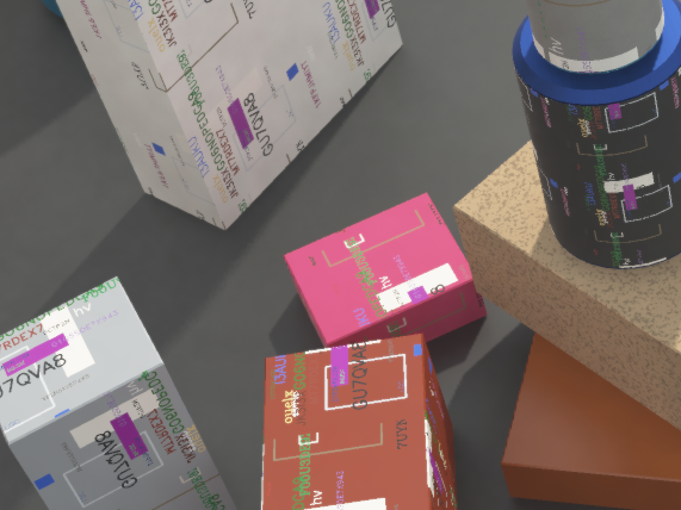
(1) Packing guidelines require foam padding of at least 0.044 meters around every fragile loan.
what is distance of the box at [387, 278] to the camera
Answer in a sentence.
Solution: The range from the camera to the box at [387, 278] is 0.915 meters.
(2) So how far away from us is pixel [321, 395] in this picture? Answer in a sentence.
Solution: The z-distance from the camera to pixel [321, 395] is 0.821 meters.
